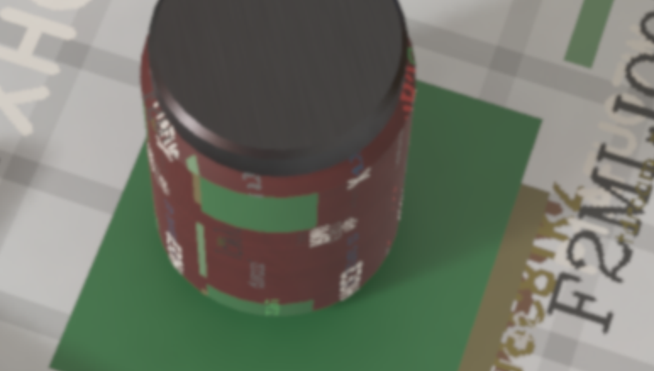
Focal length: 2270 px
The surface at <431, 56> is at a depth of 29.2 in.
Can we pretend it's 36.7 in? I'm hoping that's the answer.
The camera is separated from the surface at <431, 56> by 29.2 in.
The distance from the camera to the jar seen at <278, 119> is 23.8 in.
